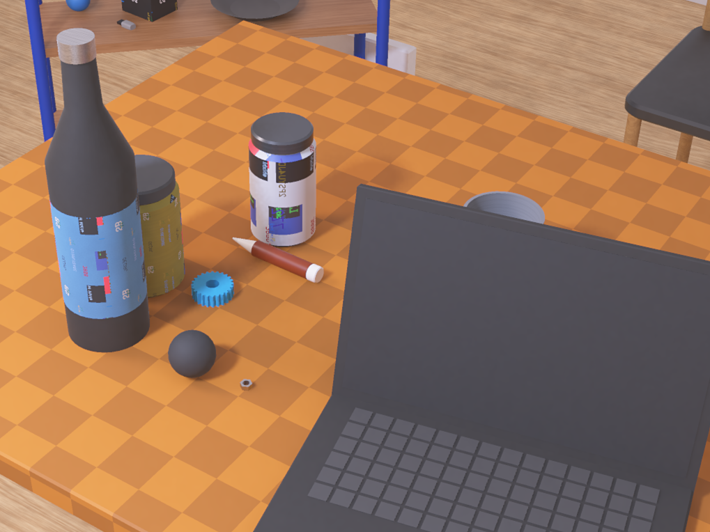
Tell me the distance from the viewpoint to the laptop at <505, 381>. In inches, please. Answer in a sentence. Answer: The scene depth at the laptop at <505, 381> is 42.8 inches.
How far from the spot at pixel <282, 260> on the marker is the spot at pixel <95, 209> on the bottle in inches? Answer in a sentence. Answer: The vector from the spot at pixel <95, 209> on the bottle to the spot at pixel <282, 260> on the marker has a length of 9.6 inches.
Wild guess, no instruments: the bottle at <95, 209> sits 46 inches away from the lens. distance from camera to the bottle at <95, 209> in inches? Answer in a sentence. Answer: Seen from the camera, the bottle at <95, 209> lies at a depth of 43.6 inches.
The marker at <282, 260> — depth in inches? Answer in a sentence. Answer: Seen from the camera, the marker at <282, 260> lies at a depth of 51.1 inches.
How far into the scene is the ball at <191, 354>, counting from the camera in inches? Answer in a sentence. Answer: The ball at <191, 354> has a depth from the camera of 45.2 inches.
